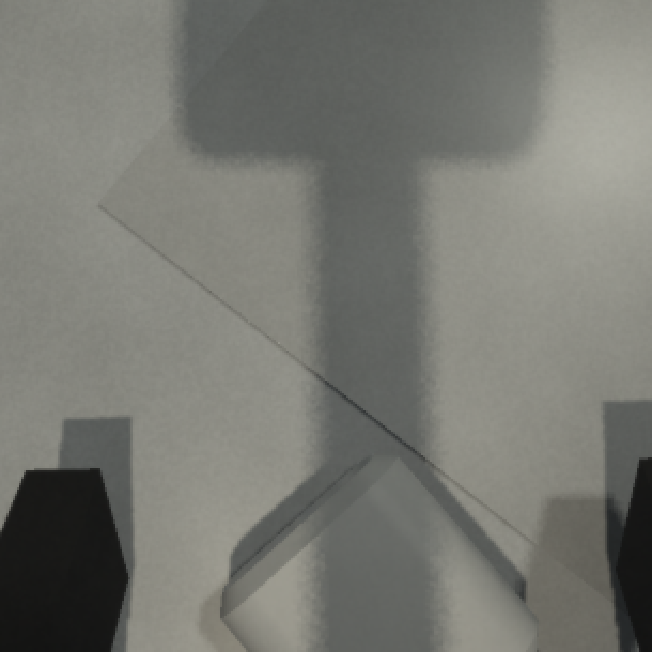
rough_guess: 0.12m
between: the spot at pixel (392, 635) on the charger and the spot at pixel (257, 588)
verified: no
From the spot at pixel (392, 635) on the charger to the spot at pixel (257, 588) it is 0.019m.
